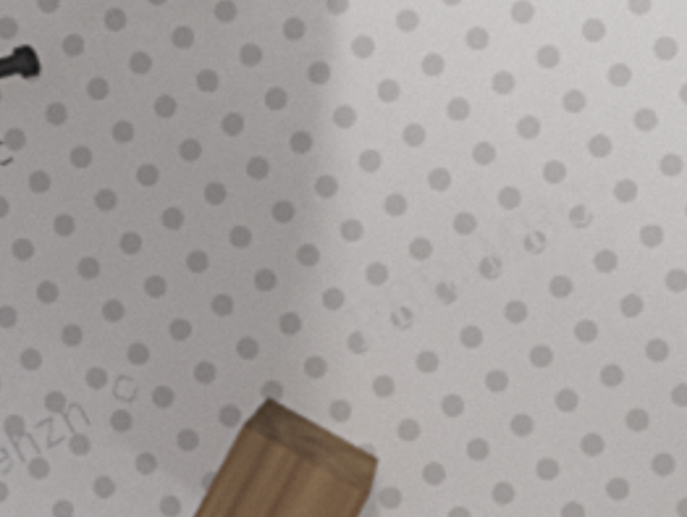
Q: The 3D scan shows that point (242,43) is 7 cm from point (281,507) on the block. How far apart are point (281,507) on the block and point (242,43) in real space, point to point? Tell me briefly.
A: Straight line: 7 cm.
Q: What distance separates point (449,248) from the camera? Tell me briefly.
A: 15 cm.
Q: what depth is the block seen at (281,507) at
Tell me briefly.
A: 13 cm from the camera.
